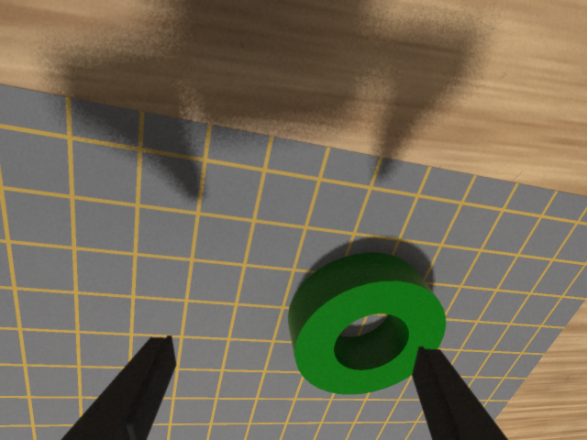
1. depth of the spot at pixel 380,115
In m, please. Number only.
0.123
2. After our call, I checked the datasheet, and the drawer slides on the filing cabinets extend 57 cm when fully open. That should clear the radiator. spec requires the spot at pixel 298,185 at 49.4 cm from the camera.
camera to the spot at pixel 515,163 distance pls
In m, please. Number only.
0.141
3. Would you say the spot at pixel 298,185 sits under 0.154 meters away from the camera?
Yes.
